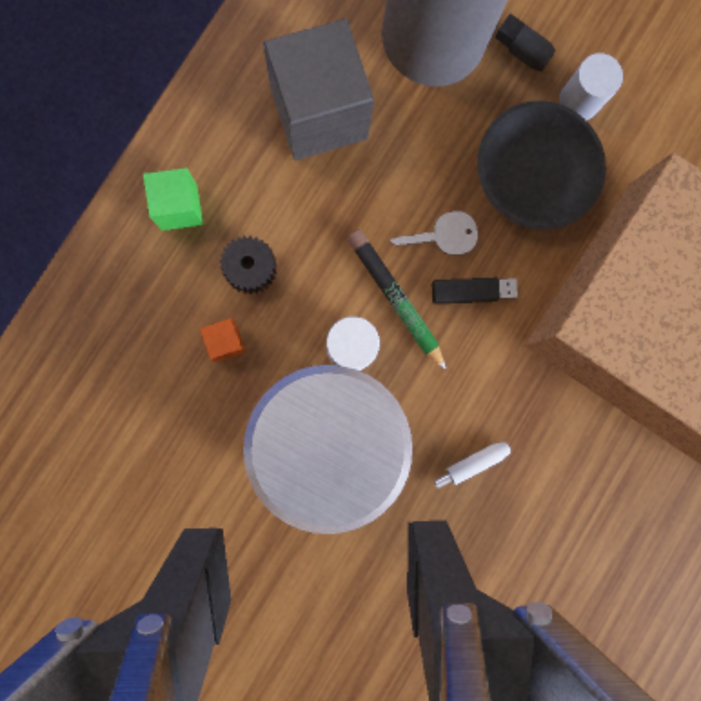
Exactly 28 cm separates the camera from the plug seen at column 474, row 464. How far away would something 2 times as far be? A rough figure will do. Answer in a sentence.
That comes to 56 cm.
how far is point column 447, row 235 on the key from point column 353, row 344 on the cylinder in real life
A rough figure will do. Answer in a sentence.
I get 8 cm.
